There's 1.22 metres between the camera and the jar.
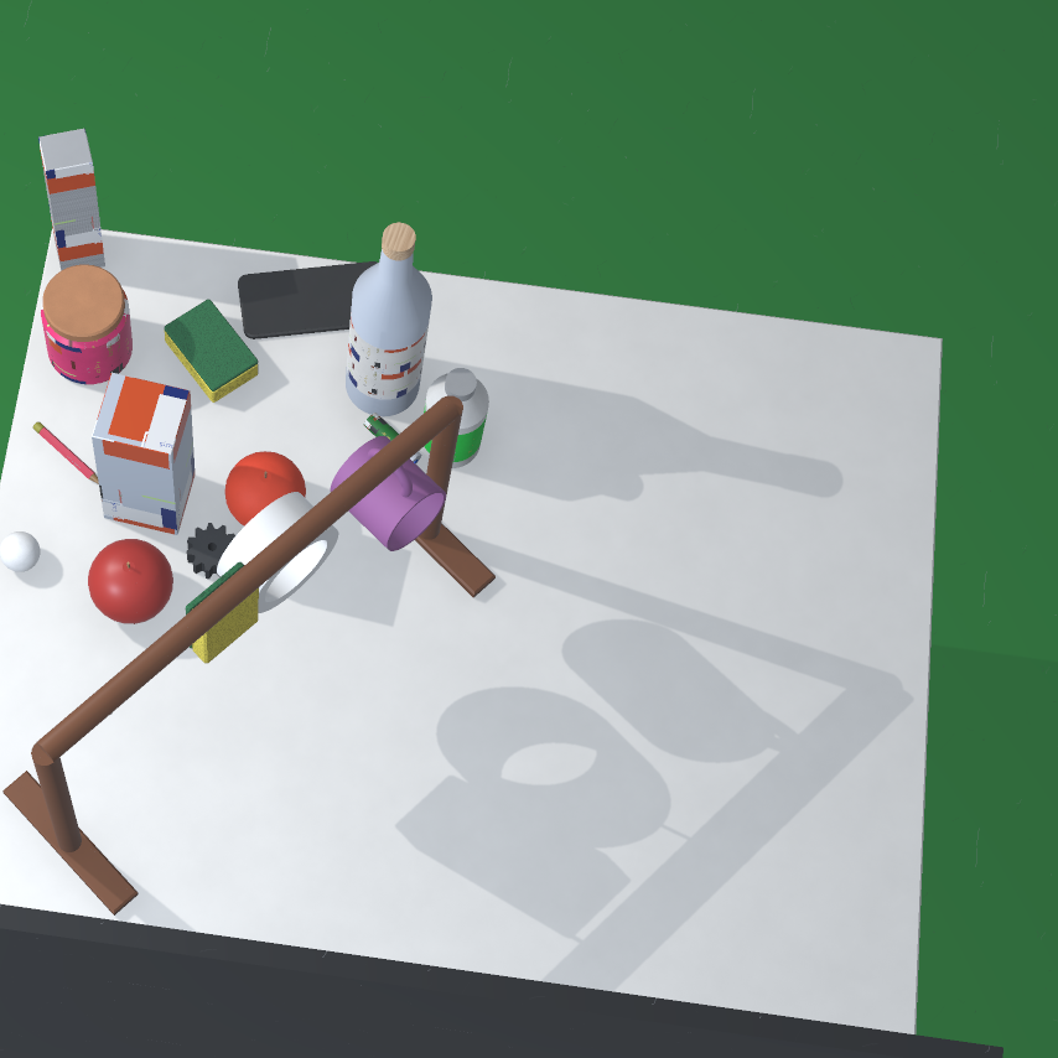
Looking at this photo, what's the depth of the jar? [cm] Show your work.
Distance ≈ 122.0 cm (as stated)
So the depth is 122.0 cm.
